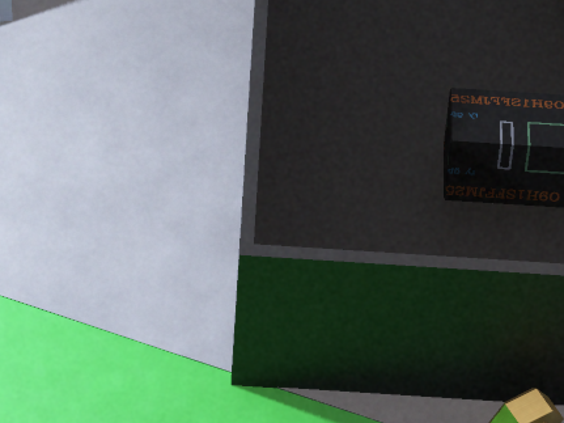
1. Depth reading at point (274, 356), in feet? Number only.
5.1
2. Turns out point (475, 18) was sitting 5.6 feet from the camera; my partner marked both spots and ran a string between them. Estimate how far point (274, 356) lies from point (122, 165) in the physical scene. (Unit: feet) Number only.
0.5
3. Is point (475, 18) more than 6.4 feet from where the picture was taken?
no
